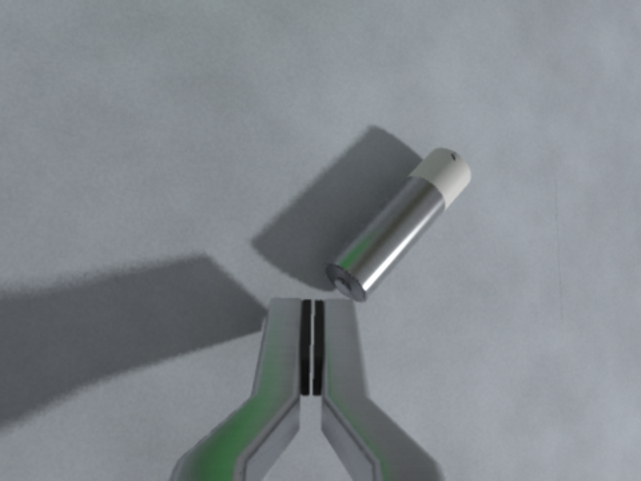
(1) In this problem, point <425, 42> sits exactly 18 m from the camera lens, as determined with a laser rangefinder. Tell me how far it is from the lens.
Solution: I think there's been a mix-up: it looks like 17.8 centimetres, not 18 m.
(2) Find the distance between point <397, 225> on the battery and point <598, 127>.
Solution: ~11.3 centimetres
